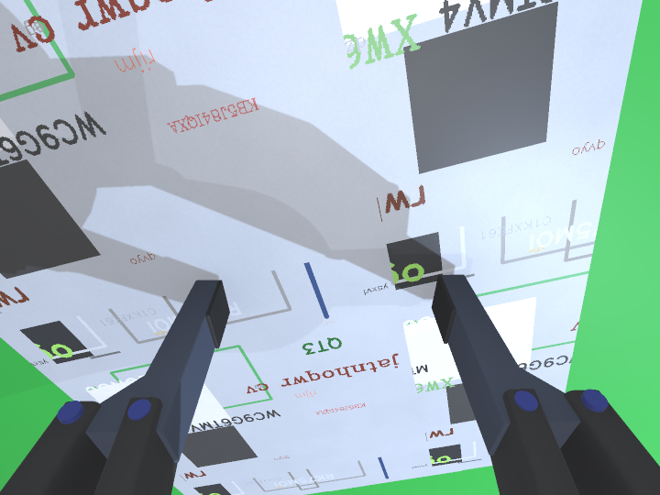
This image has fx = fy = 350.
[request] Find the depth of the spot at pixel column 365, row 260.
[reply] The depth of the spot at pixel column 365, row 260 is 11.5 cm.
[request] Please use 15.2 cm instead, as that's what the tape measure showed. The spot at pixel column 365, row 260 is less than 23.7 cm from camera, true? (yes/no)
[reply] yes
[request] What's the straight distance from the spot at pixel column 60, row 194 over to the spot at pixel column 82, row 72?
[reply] Taking depth into account, the spot at pixel column 60, row 194 and the spot at pixel column 82, row 72 are 4.7 cm apart.
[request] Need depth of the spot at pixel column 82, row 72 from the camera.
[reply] The distance from the camera to the spot at pixel column 82, row 72 is 10.8 cm.
